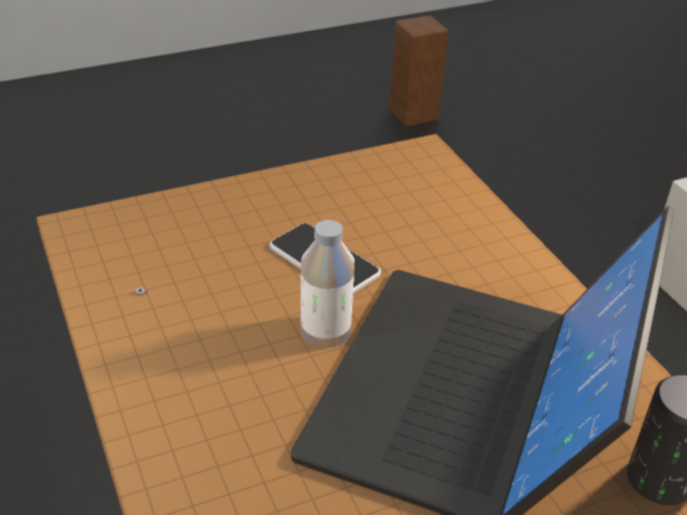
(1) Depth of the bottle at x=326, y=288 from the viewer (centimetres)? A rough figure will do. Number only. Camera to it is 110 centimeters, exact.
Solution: 110
